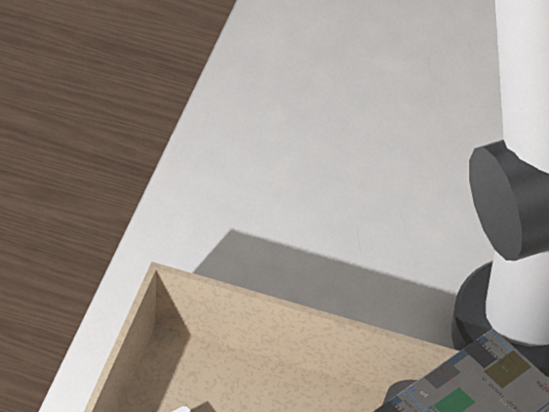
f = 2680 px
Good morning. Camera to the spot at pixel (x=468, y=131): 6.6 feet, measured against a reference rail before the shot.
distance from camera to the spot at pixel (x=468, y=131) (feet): 6.6
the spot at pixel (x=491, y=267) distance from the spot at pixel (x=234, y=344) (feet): 0.6
